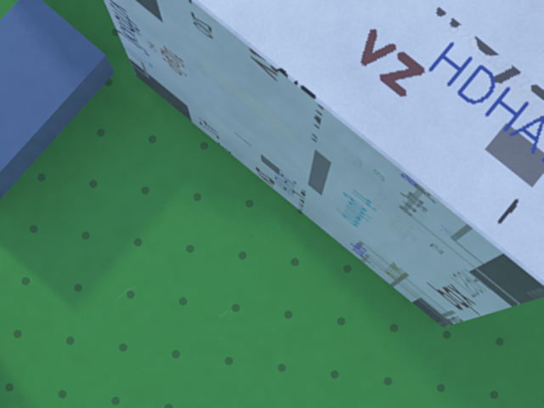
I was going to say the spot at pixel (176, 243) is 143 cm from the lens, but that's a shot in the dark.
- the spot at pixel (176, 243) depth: 54 cm.
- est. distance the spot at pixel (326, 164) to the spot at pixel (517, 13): 9 cm.
